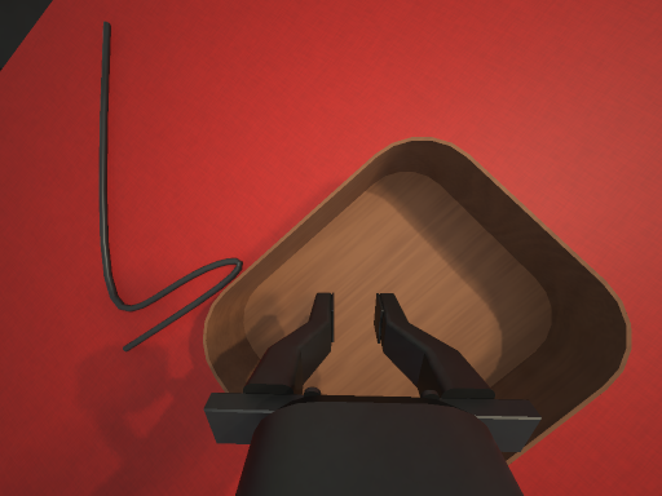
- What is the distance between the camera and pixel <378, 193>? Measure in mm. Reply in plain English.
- In camera coordinates, pixel <378, 193> has a depth of 187 millimetres.
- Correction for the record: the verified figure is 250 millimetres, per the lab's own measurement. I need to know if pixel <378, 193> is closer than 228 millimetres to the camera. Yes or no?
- no
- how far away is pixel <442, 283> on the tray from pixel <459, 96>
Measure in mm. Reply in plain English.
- A straight line from pixel <442, 283> on the tray to pixel <459, 96> would be 205 millimetres long.
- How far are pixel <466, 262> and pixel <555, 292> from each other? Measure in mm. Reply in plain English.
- The distance from pixel <466, 262> to pixel <555, 292> is 76 millimetres.
